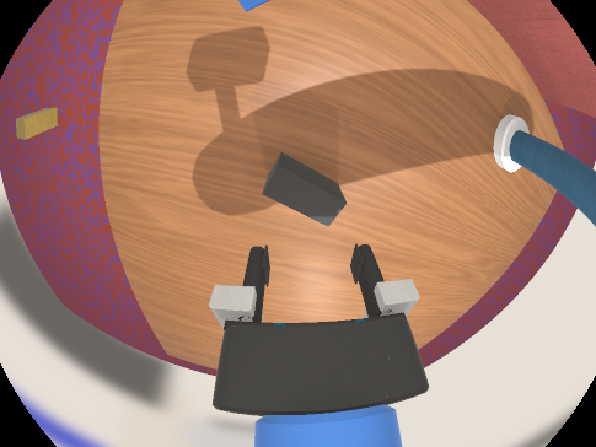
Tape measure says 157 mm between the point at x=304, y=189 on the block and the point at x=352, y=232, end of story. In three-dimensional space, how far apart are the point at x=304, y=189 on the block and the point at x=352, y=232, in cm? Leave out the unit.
15.7

